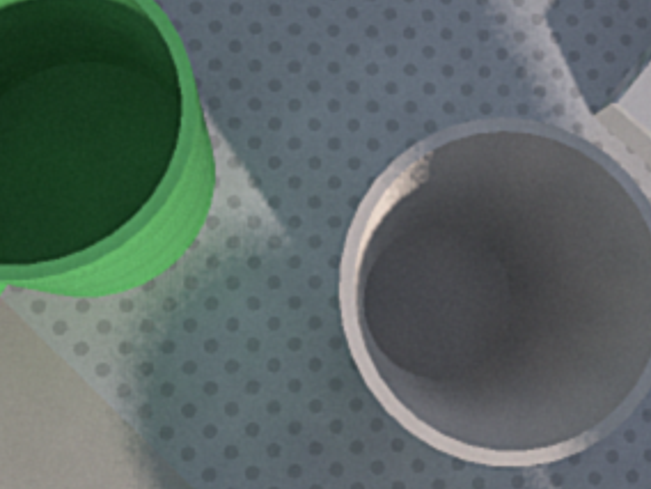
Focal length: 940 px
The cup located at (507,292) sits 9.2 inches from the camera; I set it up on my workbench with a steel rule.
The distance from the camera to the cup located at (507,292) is 9.2 inches.
